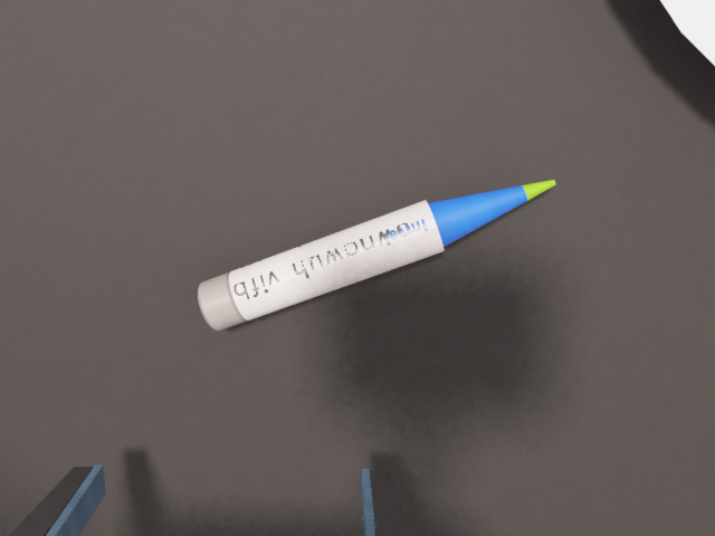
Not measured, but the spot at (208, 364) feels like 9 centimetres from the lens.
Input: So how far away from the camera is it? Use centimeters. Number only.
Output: 19
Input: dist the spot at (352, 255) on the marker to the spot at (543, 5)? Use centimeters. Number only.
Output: 8
